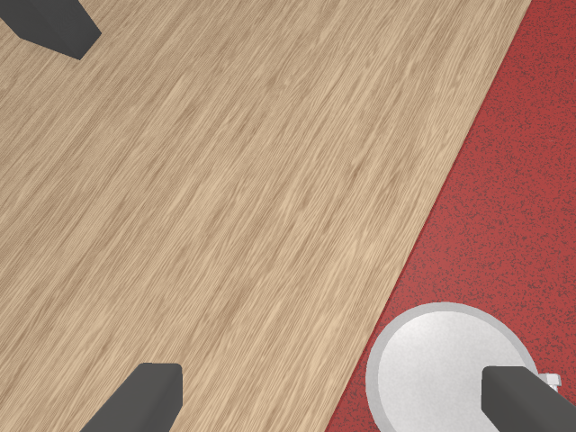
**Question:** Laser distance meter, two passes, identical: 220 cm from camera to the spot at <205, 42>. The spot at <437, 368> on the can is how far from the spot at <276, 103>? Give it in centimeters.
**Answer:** about 186.9 cm

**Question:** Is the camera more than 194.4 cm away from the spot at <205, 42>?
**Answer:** yes

